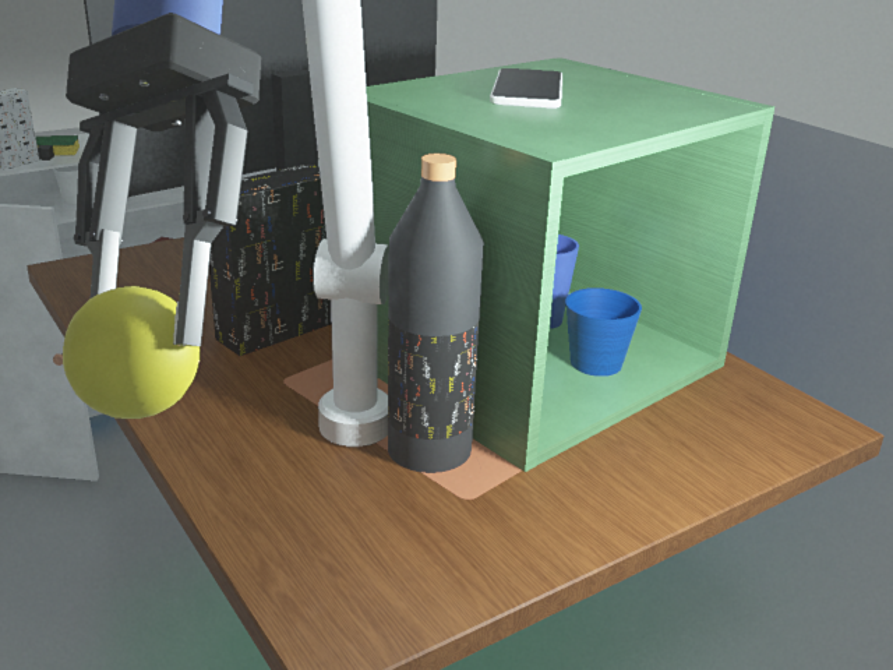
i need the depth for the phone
Its depth is about 100.8 centimeters.
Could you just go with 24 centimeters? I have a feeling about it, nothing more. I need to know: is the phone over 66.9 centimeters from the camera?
yes
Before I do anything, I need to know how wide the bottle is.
8.4 centimeters, roughly.
